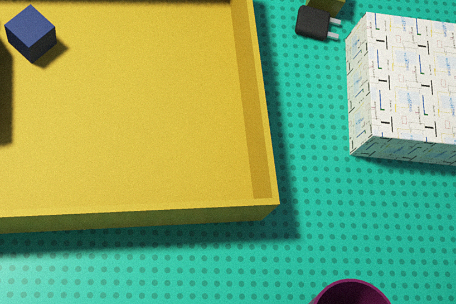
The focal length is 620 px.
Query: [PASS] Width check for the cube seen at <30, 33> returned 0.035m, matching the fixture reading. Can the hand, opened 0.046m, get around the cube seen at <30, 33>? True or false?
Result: true
